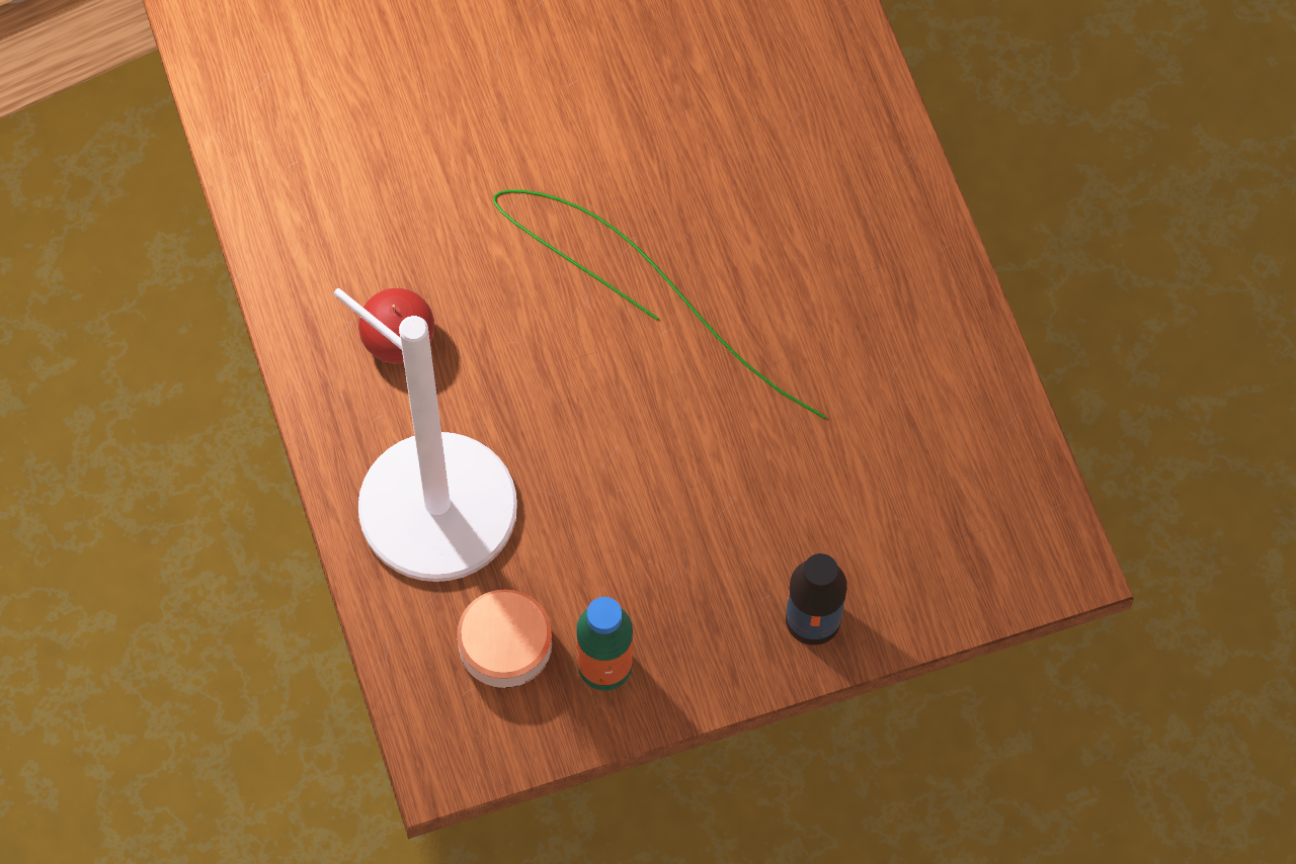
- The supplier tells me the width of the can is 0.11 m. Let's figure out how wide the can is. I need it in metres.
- The stated value is 0.11 m.
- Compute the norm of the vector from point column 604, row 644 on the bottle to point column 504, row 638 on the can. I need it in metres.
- Straight line: 0.16 m.
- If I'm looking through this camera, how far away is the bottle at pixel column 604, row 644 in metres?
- 3.72 m.
